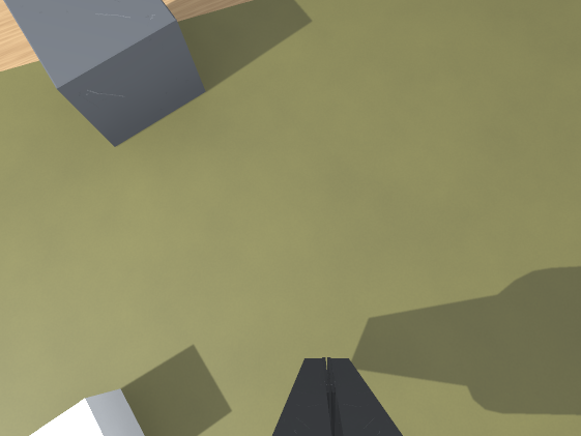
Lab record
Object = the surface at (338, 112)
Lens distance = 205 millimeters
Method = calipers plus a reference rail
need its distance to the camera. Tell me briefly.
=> 205 millimeters from the camera.
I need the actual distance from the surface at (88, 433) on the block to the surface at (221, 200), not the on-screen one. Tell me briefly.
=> Straight line: 101 millimeters.
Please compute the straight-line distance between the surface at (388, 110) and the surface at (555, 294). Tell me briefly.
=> Straight line: 107 millimeters.
